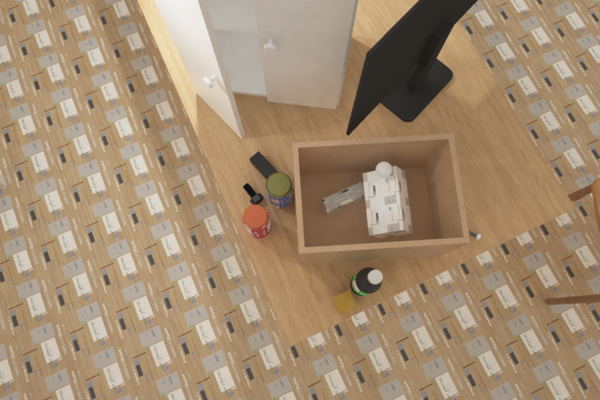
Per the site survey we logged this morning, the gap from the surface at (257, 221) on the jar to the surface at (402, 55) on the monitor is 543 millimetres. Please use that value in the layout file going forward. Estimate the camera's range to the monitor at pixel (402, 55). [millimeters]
1102
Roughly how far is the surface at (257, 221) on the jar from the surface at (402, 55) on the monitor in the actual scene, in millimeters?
543
